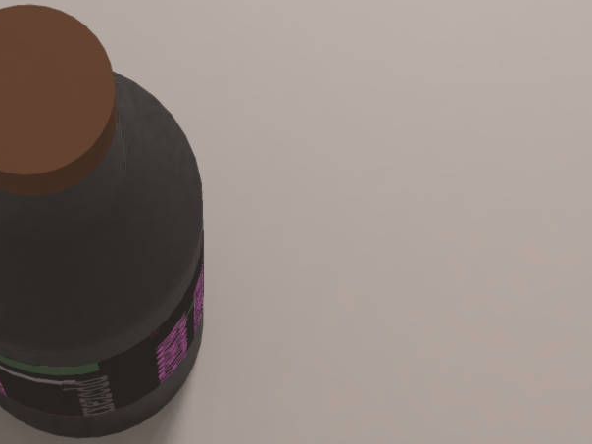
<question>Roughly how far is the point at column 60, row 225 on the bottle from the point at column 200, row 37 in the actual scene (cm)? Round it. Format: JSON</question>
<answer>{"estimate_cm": 21}</answer>
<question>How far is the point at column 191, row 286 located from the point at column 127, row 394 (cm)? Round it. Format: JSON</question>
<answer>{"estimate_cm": 6}</answer>
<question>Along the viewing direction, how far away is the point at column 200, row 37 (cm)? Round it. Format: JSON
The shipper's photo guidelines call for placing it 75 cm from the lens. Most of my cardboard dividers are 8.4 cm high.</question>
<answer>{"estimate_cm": 73}</answer>
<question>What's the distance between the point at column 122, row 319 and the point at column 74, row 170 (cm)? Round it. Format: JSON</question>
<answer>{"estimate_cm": 8}</answer>
